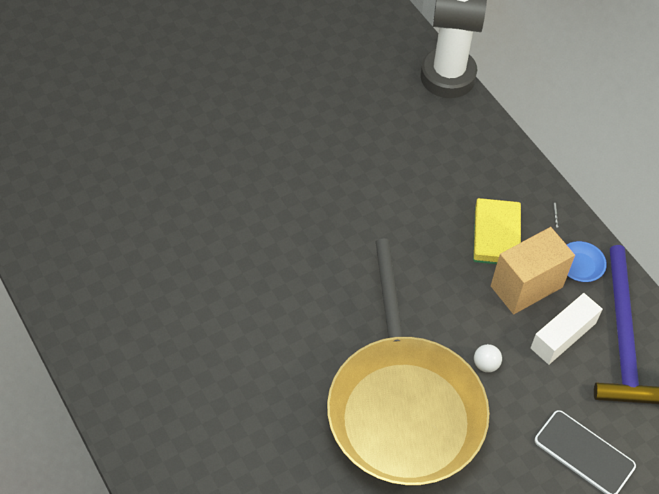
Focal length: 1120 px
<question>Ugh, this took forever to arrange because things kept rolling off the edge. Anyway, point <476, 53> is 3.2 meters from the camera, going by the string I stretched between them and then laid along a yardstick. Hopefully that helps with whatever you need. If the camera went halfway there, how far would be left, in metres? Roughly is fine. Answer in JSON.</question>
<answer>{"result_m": 1.6}</answer>
